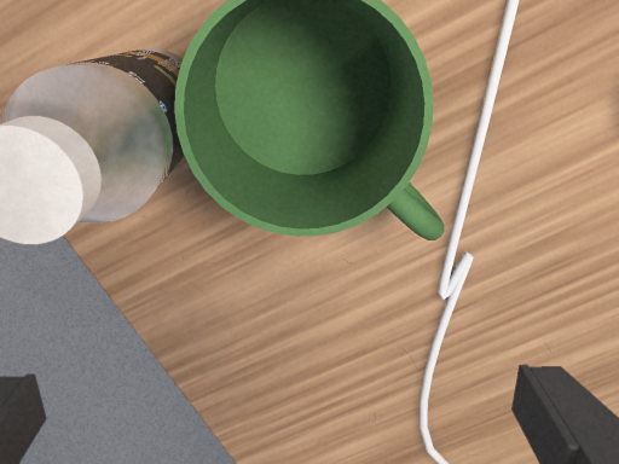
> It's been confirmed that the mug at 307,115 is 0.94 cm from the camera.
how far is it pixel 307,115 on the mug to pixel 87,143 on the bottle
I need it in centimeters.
about 12.8 cm
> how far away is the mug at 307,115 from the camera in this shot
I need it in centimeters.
Roughly 25 cm. The 0.94 cm figure must have the wrong number or unit.
